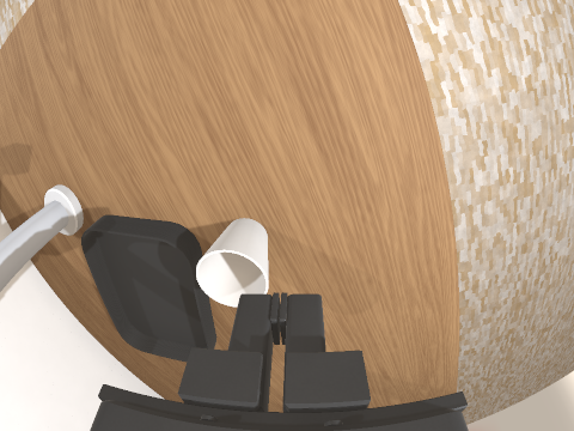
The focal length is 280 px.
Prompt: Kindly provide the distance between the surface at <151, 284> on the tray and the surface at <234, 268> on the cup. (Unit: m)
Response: 0.193 m

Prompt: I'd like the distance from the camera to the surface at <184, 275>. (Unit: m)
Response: 0.433 m

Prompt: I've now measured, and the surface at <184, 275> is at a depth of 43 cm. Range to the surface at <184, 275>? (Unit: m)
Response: 0.43 m

